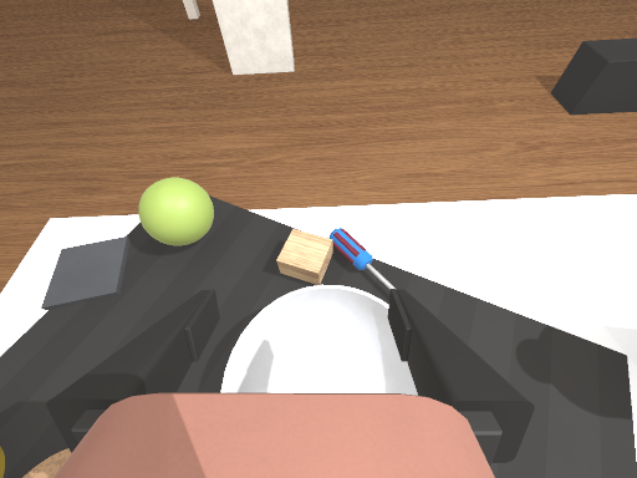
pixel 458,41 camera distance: 79.8 in
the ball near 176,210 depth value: 10 in
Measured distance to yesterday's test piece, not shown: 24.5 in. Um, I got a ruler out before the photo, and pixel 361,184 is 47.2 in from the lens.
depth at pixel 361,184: 47.2 in
